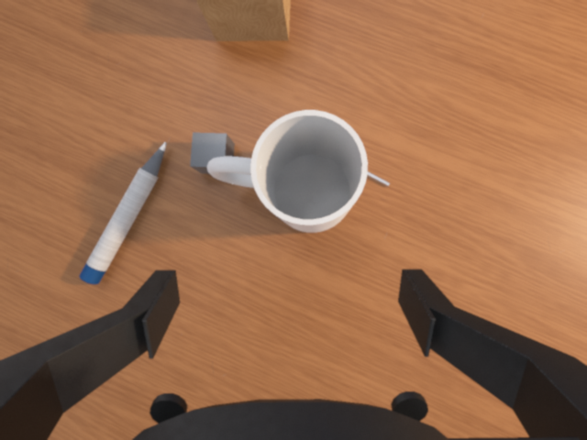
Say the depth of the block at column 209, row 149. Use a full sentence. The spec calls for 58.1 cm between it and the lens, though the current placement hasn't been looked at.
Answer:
The block at column 209, row 149 has a depth from the camera of 27.2 cm.
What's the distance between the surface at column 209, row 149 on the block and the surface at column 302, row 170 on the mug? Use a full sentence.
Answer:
A string stretched from the surface at column 209, row 149 on the block to the surface at column 302, row 170 on the mug would measure 7.3 cm.
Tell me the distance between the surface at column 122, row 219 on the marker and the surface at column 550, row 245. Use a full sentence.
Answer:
A string stretched from the surface at column 122, row 219 on the marker to the surface at column 550, row 245 would measure 33 cm.
